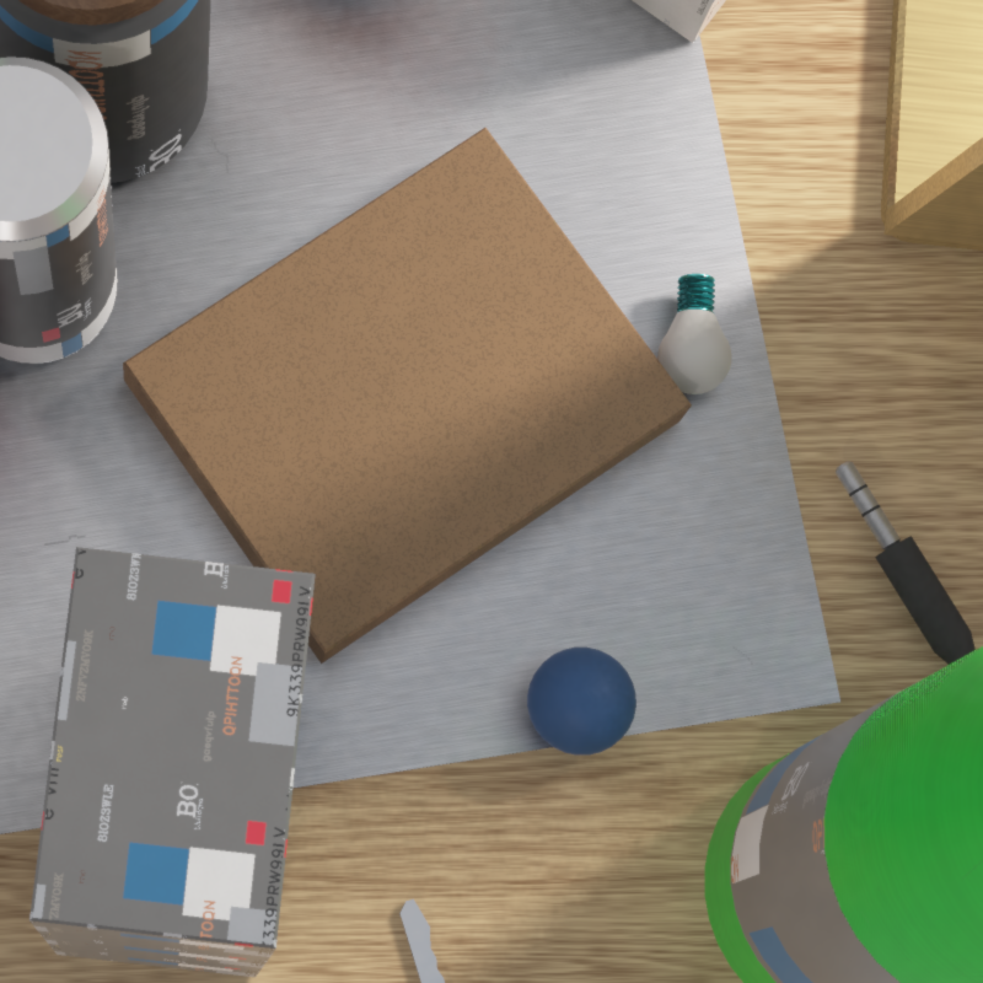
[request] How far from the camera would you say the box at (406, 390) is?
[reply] 83.4 centimeters
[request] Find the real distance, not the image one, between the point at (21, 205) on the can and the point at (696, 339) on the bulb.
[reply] 23.3 centimeters
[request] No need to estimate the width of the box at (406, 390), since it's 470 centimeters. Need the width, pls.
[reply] I think there's been a mix-up: it looks like 14.1 centimeters, not 470 centimeters.
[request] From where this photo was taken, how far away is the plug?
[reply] 83.3 centimeters
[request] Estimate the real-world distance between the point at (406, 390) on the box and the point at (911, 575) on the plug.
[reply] 16.7 centimeters
